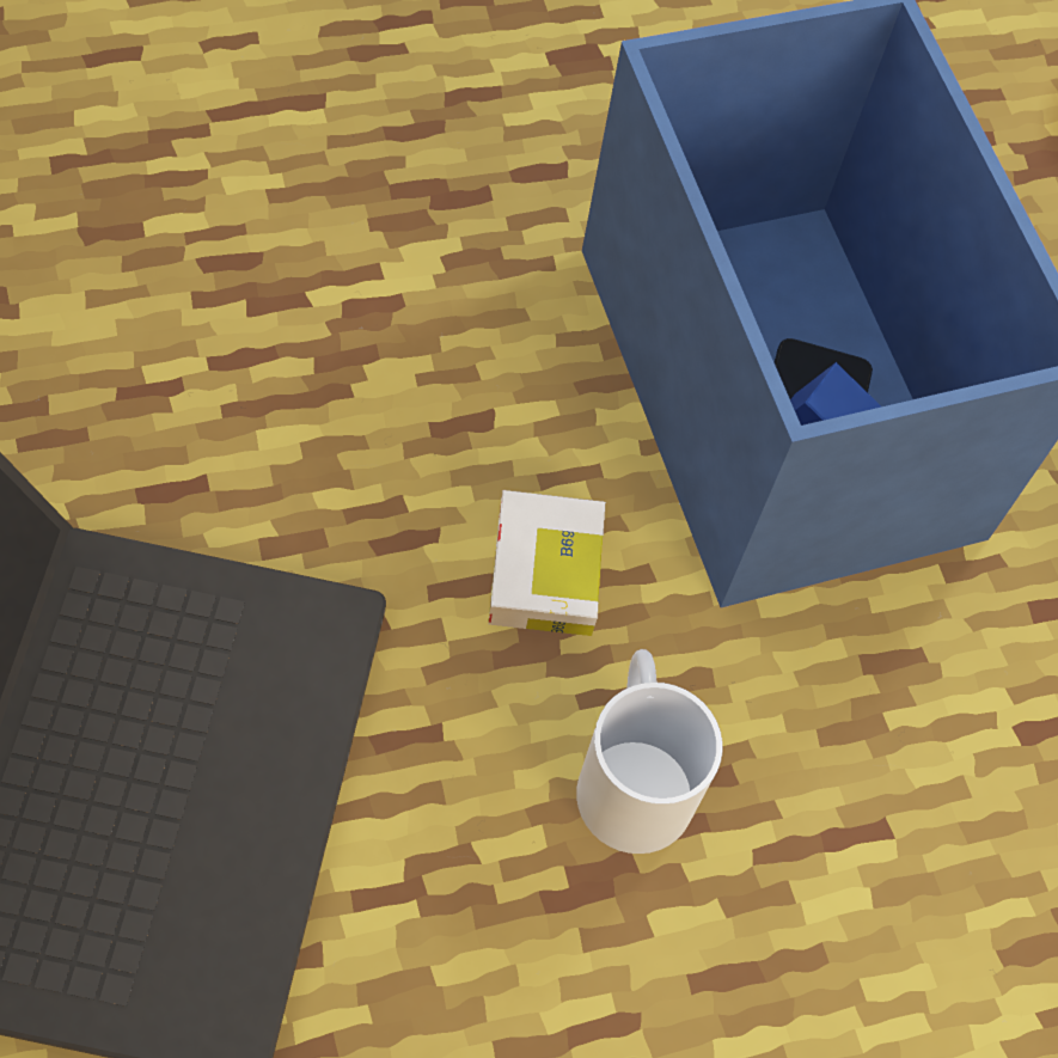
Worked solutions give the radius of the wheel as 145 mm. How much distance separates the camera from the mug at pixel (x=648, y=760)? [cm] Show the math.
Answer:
True size ≈ 7.8 cm
Edge pixels: (595, 730), (705, 789)
Size in pixels = sqrt((705 - 595)^2 + (789 - 730)^2) = 125 px
Focal length ≈ 1780 px
Distance = focal length * true size / size in pixels = 1780 * 7.8 / 125 = 111.1 cm
